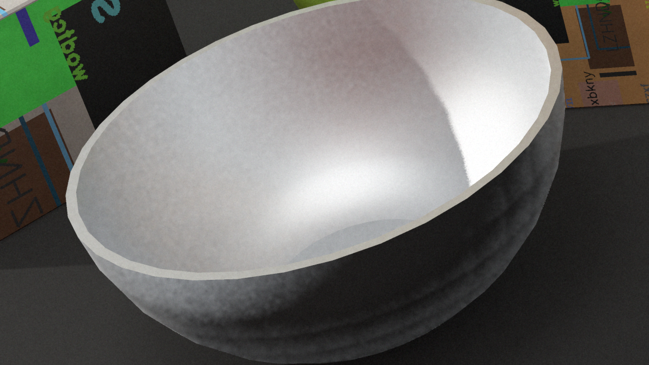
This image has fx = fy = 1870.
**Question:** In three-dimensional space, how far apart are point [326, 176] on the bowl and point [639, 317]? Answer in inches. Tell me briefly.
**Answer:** Estimated: 4.7 in.

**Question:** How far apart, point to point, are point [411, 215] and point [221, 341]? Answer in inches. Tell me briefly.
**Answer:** Just about 3.7 in.

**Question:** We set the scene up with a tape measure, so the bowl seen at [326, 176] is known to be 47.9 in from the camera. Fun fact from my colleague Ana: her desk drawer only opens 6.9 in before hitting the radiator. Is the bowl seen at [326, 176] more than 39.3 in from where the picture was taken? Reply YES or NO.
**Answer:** YES.

